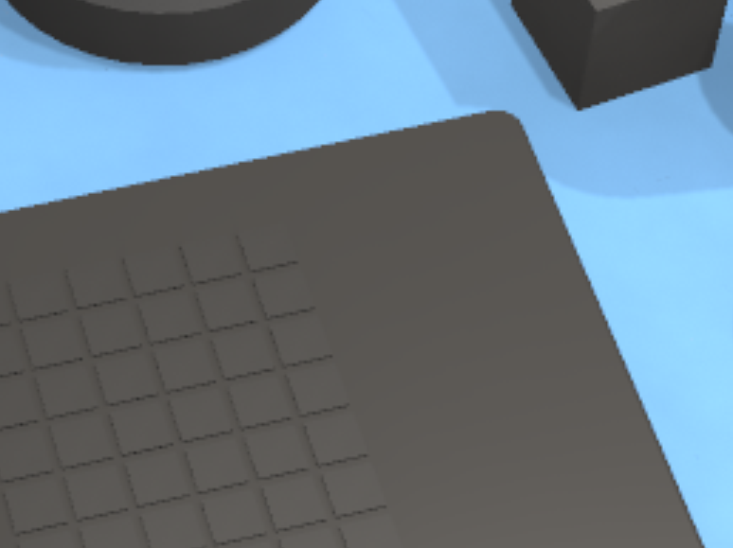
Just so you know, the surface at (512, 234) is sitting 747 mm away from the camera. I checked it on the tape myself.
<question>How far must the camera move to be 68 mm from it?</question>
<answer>679 mm</answer>
